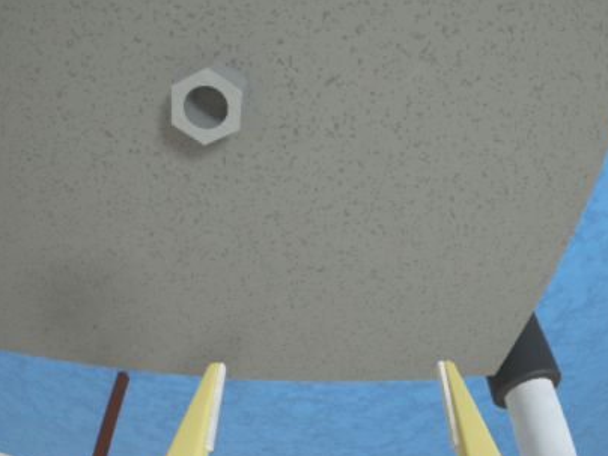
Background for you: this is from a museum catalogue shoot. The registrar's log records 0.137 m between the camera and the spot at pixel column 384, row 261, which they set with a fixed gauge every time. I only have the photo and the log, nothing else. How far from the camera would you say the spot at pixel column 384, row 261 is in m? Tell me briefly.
You said it's 0.137 m.
